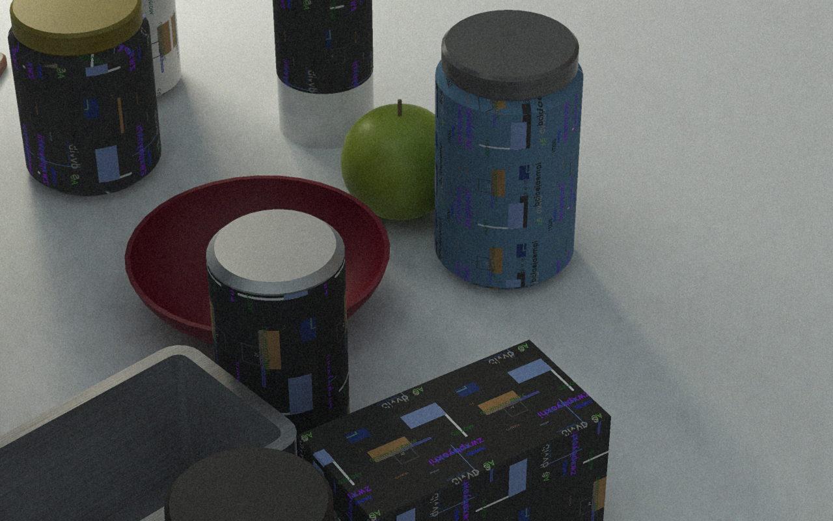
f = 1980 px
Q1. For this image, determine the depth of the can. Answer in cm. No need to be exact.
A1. 92 centimetres

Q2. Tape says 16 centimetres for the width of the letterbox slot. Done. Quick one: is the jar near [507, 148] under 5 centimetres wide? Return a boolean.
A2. false

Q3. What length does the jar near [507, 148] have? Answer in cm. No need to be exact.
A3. 15 centimetres

